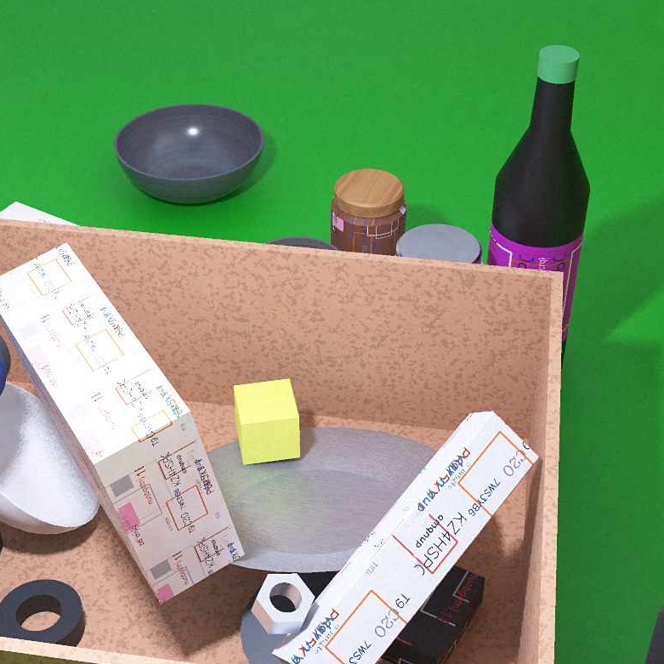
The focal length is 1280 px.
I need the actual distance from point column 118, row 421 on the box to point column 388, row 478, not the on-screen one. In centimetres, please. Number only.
29.3
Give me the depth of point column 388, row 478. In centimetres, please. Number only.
98
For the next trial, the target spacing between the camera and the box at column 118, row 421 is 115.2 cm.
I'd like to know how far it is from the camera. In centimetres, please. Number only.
74.8
